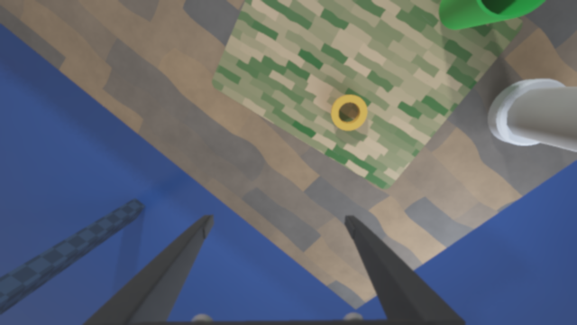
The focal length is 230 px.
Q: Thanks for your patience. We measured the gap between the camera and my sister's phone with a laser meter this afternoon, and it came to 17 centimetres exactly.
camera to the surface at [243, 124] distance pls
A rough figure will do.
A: 39 centimetres
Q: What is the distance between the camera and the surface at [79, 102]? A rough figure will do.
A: 131 centimetres
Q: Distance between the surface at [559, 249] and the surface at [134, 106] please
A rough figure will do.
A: 198 centimetres
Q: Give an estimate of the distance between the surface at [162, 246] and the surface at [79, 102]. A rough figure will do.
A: 100 centimetres
